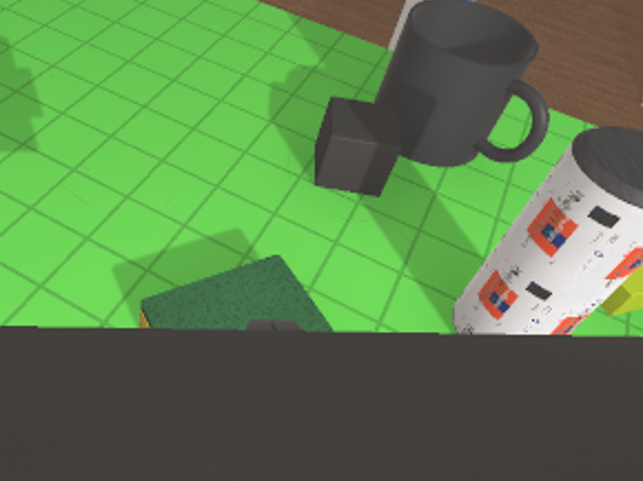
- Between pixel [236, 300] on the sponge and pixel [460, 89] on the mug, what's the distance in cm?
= 21.7
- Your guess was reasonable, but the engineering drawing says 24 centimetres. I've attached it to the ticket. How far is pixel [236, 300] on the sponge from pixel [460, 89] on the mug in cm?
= 24
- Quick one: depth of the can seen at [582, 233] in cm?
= 32.5
